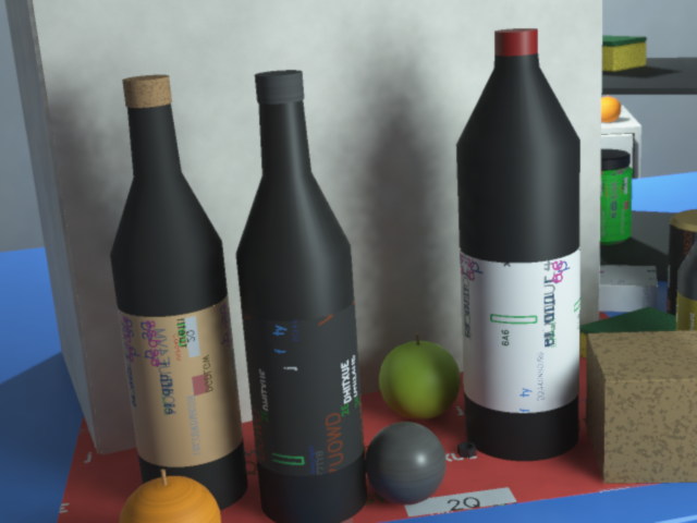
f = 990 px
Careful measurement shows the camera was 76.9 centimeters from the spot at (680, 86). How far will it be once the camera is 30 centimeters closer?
46.9 centimeters
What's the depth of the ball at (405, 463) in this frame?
48.9 centimeters
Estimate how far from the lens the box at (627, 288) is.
74.5 centimeters
